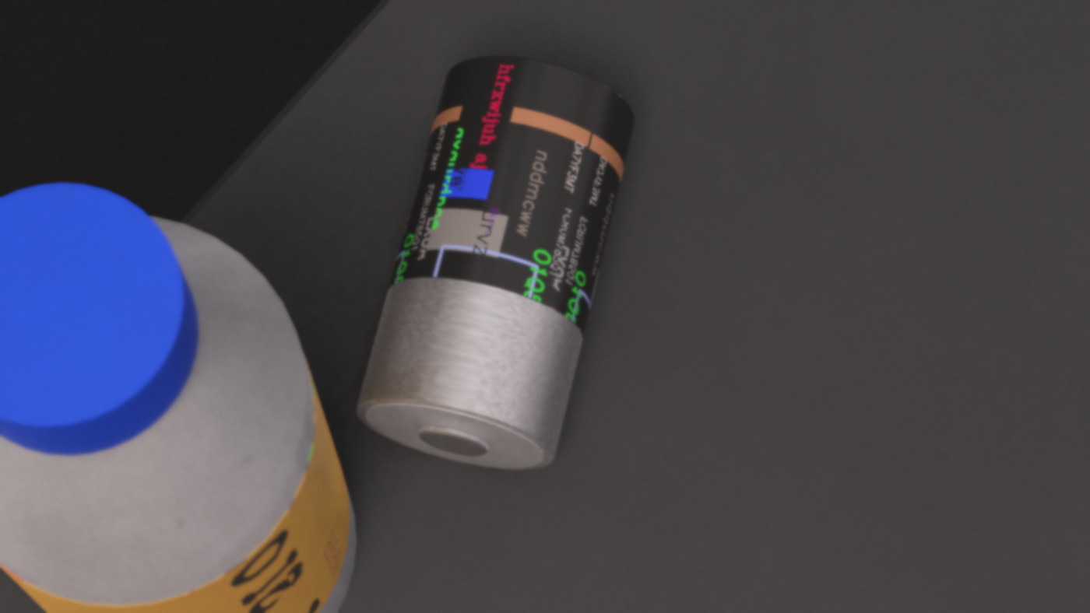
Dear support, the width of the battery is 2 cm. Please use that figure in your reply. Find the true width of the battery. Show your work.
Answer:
True size = 2.0 cm (from the question)
There's nothing to calculate: the width is 2.0 cm.
